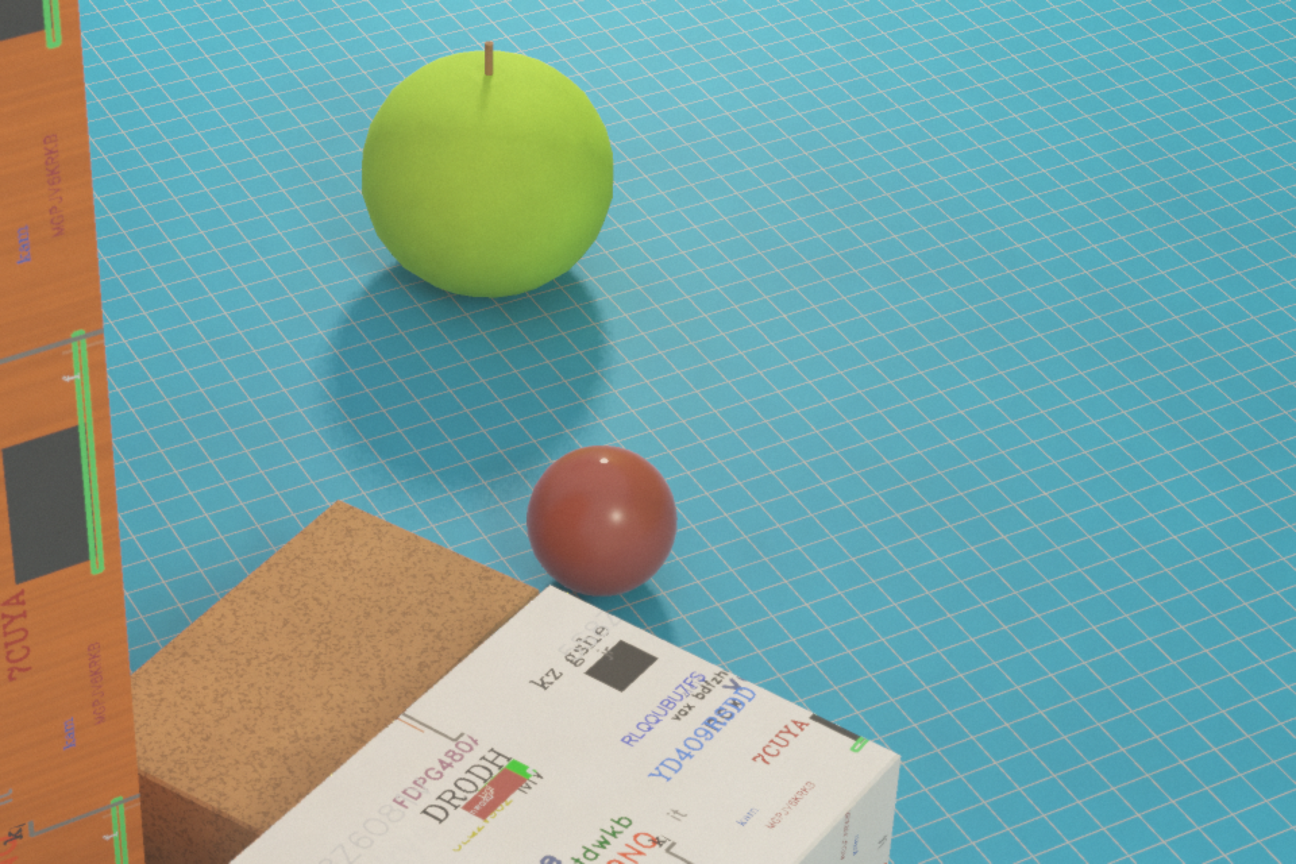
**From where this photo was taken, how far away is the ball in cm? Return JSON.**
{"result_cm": 84}

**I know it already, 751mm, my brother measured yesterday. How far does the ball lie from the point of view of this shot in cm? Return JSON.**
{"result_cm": 75.1}

